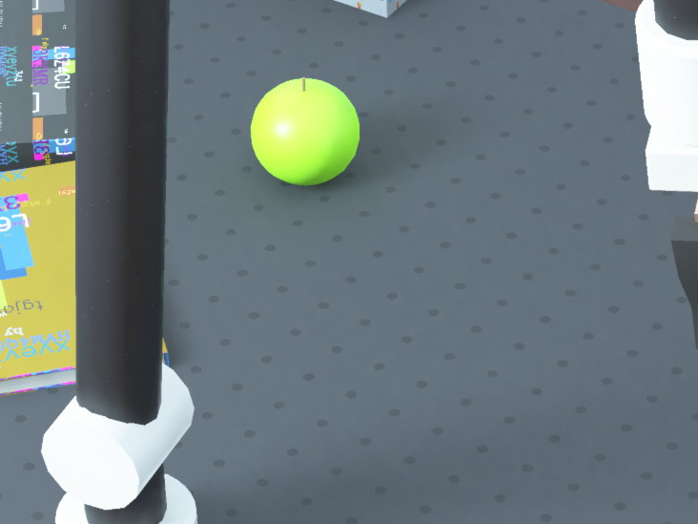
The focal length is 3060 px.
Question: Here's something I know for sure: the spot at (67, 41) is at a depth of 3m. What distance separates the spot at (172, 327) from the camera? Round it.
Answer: 2.7m.

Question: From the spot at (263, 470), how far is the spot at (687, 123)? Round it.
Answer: 0.7m.

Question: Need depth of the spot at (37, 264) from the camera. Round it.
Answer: 2.7m.

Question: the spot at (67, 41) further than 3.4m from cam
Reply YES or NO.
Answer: NO.

